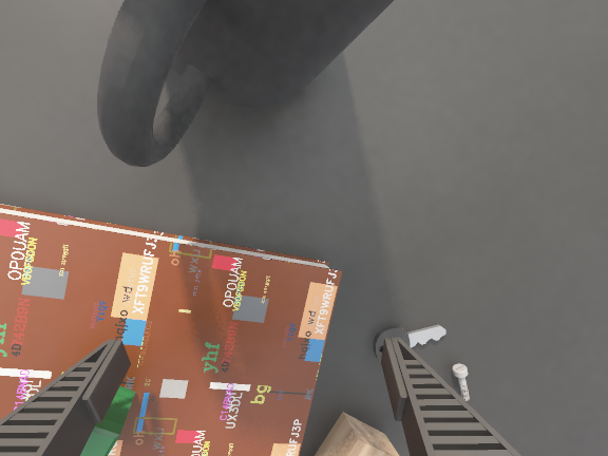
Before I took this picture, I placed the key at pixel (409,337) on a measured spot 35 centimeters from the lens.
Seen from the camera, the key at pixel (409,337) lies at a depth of 35 centimeters.
